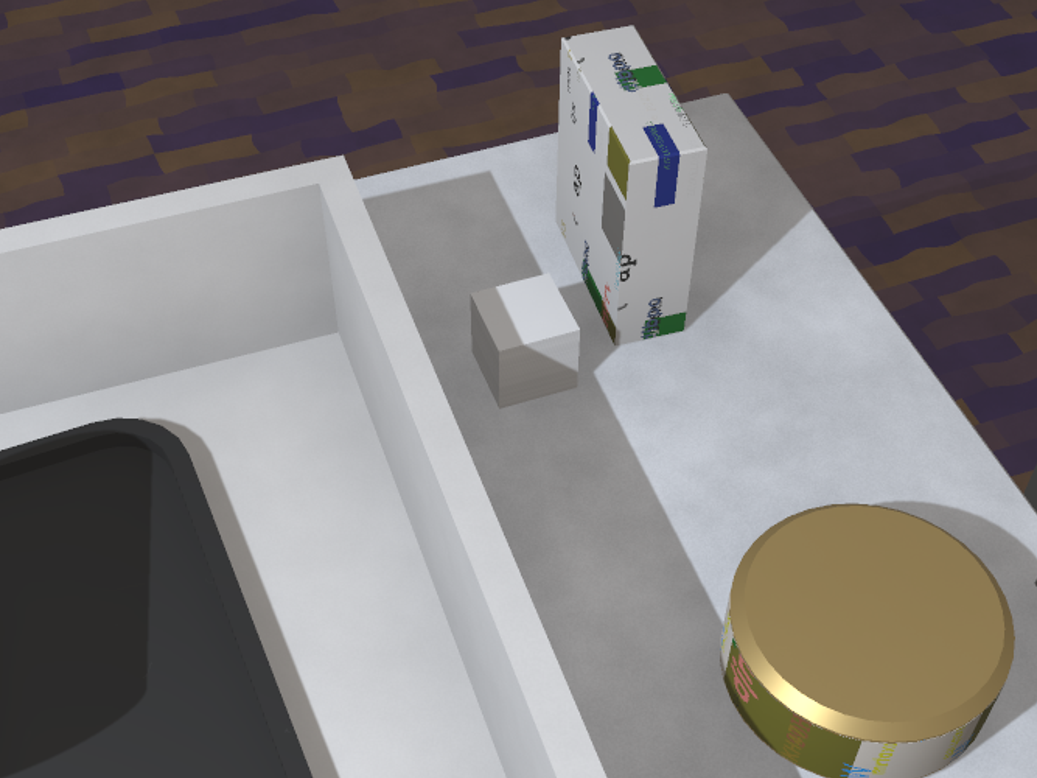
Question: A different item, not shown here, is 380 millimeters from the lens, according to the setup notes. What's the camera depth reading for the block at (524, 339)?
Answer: Looks like 514 millimeters.

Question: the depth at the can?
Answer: Approximately 432 millimeters.

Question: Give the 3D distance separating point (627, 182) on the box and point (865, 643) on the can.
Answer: Estimated: 172 millimeters.

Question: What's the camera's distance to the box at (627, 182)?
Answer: That's 492 millimeters.

